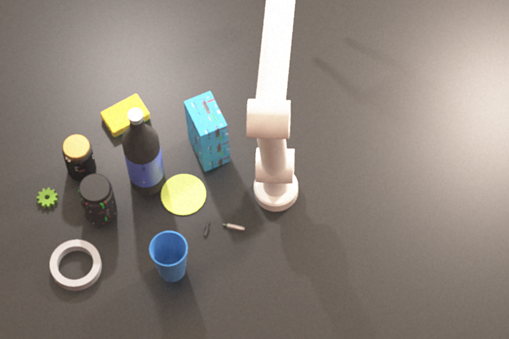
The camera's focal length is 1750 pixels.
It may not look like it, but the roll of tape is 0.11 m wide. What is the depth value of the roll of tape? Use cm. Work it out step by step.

True size ≈ 11.0 cm, as given
Edge pixels: (50, 265), (101, 265)
Size in the image = 101 - 50 = 51 px
Depth = focal length * true size / size in the image = 1750 * 11.0 / 51 = 377.5 cm
